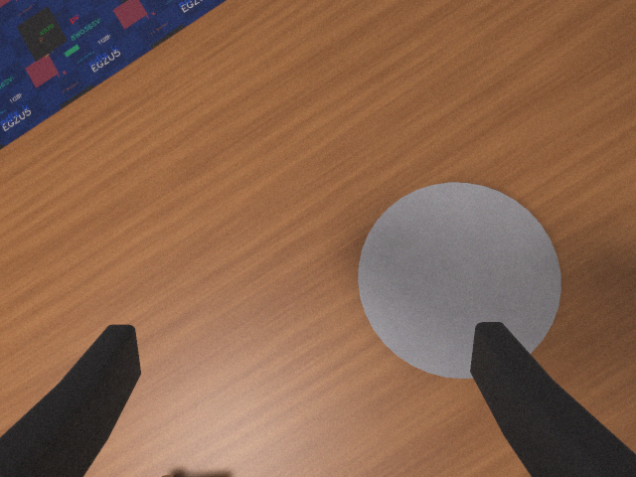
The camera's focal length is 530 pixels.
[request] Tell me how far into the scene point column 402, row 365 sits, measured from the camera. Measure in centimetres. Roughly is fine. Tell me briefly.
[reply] Maybe 23 cm.
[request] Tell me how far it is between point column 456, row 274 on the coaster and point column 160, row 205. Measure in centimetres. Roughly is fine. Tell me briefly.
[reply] Roughly 14 cm in a straight line.
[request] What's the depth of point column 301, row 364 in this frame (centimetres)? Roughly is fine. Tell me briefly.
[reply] Looks like 24 cm.
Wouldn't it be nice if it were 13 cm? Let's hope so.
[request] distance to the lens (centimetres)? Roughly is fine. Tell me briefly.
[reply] Close to 24 cm.
